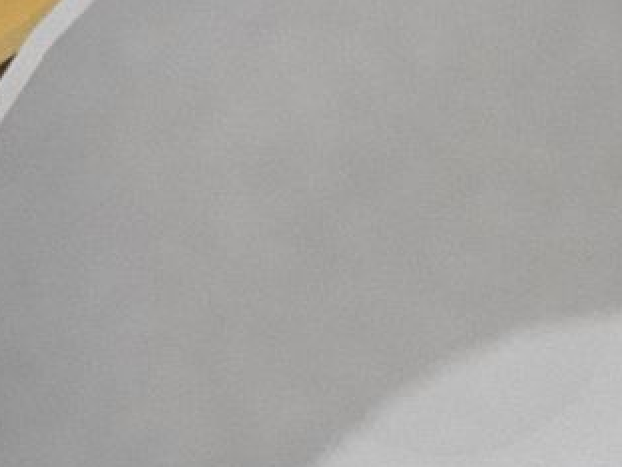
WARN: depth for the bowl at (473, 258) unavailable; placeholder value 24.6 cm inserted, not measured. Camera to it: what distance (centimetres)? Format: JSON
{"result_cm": 17.4}
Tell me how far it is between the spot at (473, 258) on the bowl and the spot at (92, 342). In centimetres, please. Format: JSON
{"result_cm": 6.7}
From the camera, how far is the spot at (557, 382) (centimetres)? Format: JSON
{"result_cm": 17.8}
